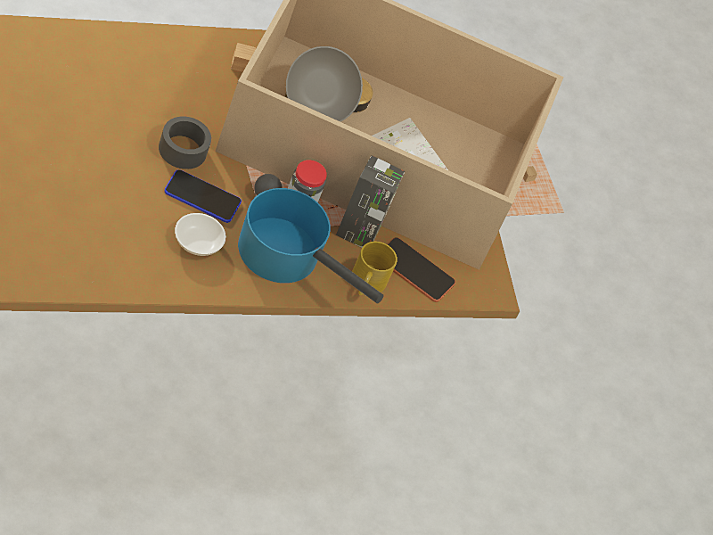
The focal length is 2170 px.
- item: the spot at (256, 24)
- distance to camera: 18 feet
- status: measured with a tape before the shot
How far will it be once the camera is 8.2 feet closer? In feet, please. 9.8 feet
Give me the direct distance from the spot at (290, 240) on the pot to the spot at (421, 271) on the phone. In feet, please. 0.8 feet
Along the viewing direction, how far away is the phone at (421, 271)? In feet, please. 13.2 feet
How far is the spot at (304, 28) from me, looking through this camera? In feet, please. 14 feet
